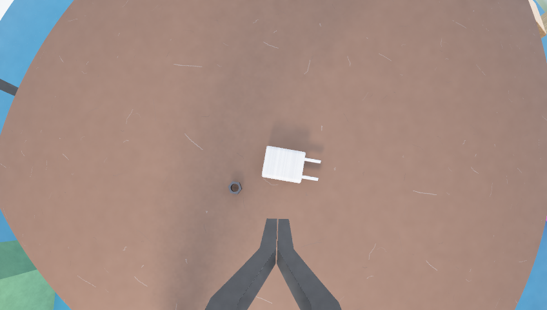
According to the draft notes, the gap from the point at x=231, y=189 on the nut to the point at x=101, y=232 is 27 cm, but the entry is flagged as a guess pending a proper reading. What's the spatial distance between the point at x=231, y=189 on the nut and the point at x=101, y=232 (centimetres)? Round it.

20 cm

